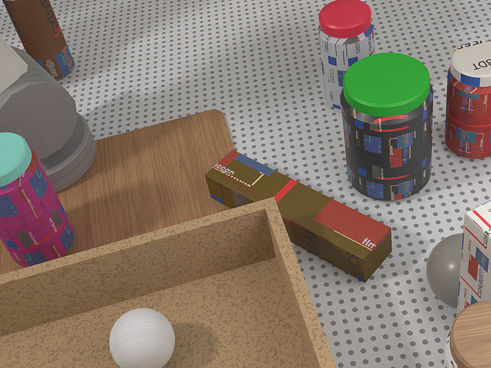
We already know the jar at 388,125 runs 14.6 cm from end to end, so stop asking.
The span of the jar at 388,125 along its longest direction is 14.6 cm.
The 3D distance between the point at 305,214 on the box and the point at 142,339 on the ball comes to 19.6 cm.
